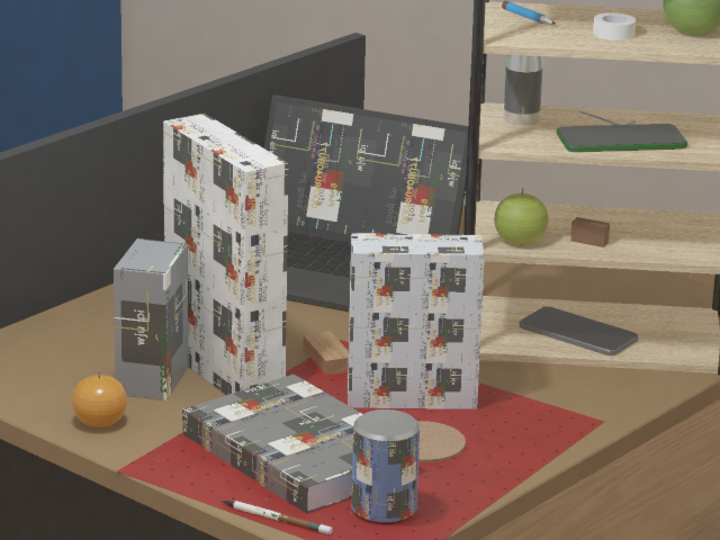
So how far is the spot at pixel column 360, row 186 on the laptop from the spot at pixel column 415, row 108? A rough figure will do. 7 feet
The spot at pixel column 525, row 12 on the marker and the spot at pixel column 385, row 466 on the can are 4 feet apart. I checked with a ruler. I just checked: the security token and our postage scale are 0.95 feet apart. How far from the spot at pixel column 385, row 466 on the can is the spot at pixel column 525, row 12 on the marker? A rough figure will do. 4 feet
